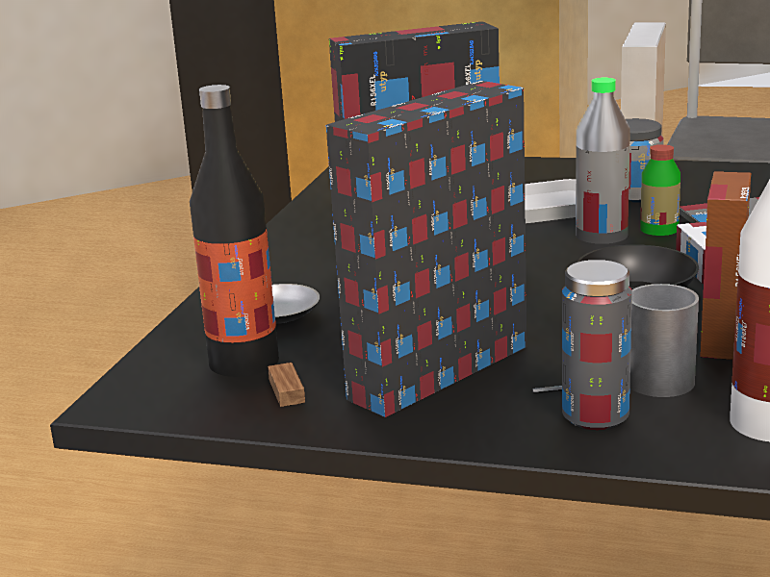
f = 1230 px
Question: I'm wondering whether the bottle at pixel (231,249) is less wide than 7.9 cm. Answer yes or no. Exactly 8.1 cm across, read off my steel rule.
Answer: No.

